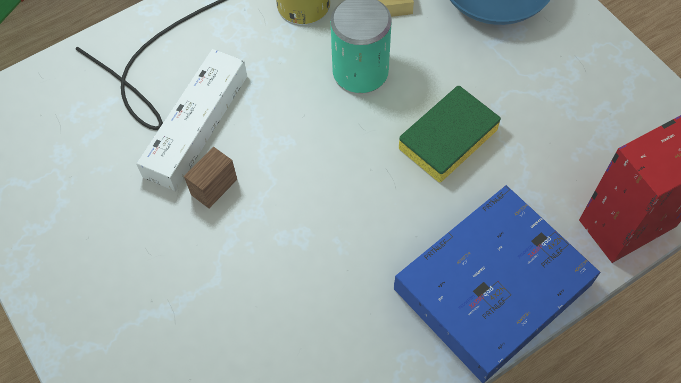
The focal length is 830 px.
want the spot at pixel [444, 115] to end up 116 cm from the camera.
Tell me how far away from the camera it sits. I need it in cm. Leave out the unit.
103.5
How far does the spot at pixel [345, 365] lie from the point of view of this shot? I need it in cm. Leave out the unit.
91.9
